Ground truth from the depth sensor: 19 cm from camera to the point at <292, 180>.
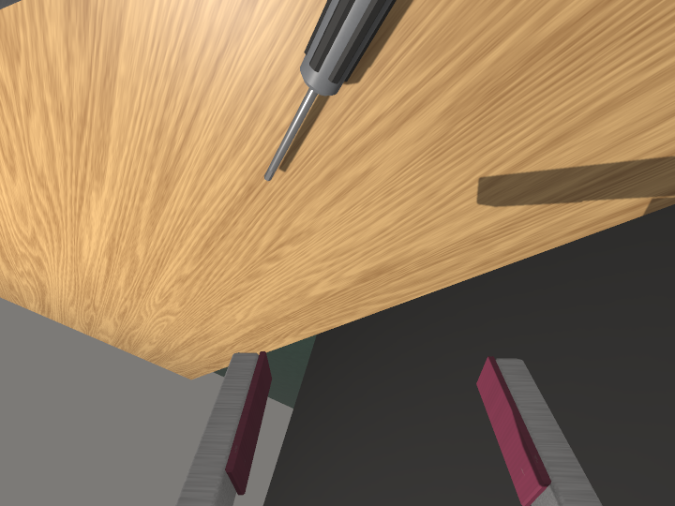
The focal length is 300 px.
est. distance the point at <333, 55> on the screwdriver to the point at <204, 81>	8 cm
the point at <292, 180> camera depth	19 cm
